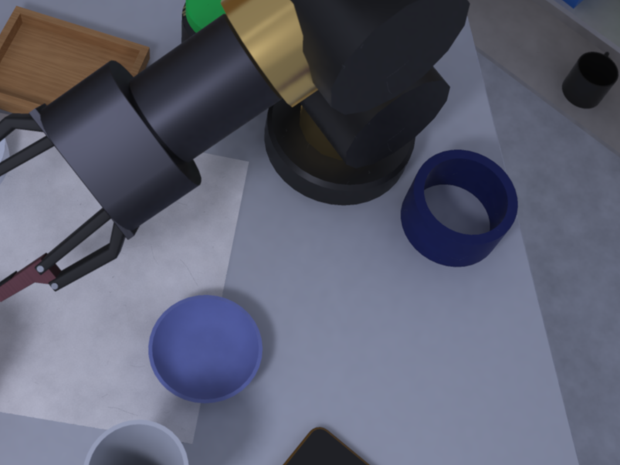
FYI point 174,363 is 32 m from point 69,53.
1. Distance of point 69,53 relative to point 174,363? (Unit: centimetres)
That 32 m doesn't fit this picture. I'd estimate 31.9 centimeters.
